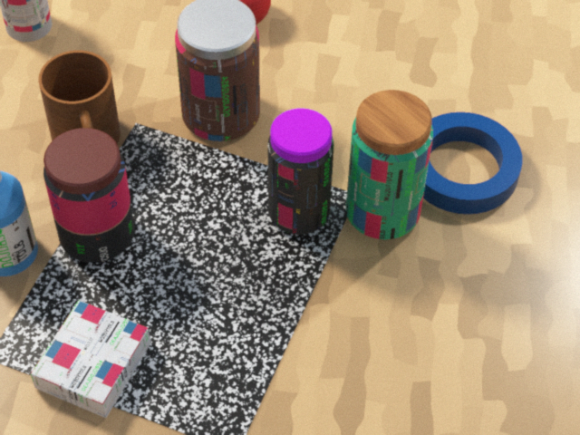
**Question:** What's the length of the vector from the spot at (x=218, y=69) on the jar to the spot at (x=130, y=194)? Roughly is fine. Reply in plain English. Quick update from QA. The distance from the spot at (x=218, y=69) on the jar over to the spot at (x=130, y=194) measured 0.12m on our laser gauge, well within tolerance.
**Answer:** That's given as 0.12m.

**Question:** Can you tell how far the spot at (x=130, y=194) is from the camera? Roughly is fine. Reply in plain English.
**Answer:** It's 0.93m away.

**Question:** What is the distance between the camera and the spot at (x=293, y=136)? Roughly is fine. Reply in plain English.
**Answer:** The depth is 0.84m.

